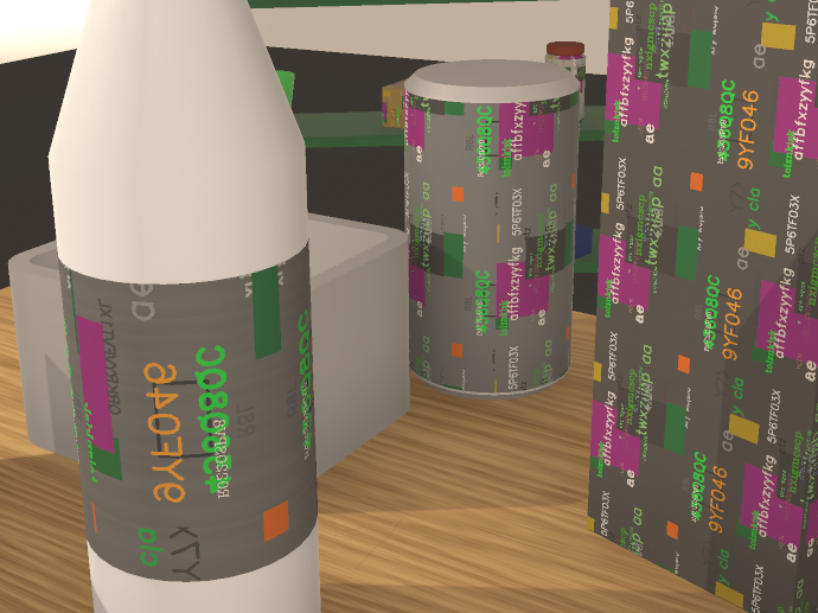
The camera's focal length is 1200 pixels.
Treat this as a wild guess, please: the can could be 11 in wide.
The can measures 2.5 in across.
